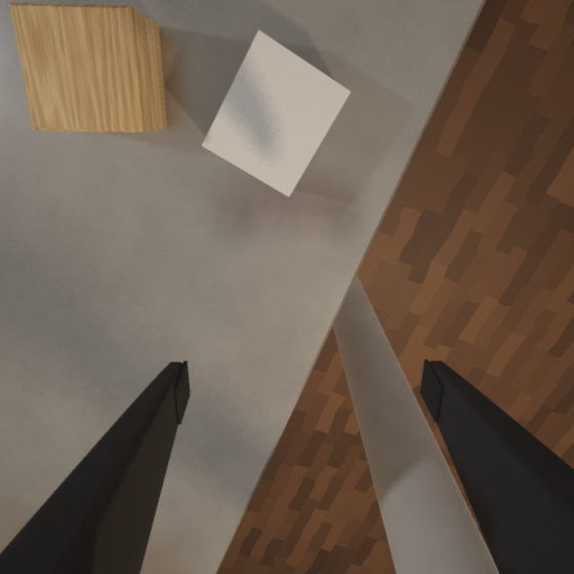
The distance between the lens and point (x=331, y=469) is 147 centimeters.
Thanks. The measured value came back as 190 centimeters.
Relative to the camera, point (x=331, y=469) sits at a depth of 190 centimeters.
